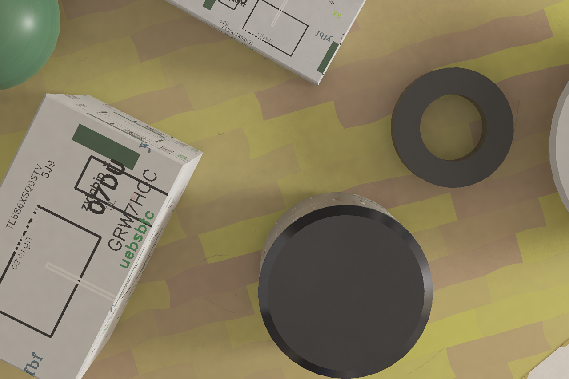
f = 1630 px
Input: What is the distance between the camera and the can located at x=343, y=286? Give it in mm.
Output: The depth is 686 mm.
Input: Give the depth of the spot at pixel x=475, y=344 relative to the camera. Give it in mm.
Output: Around 799 mm.
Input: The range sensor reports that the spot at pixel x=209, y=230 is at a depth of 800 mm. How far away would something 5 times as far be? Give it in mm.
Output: Going by the figure you gave, it's 4000 mm.
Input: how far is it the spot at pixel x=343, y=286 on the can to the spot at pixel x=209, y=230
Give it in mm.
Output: It comes to 127 mm.
